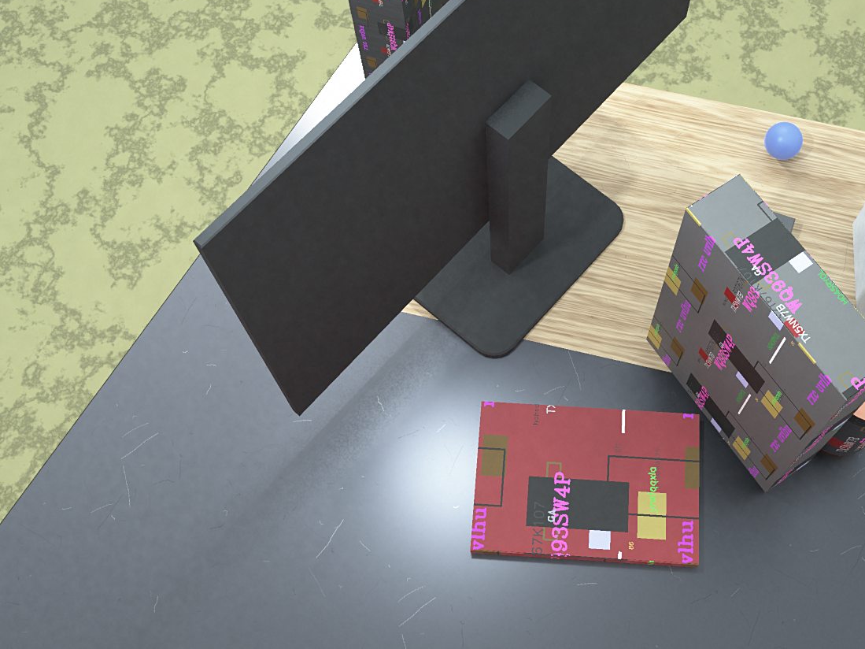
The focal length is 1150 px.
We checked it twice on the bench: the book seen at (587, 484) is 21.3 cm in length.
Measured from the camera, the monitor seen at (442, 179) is 95 cm away.
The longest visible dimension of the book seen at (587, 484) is 21.3 cm.
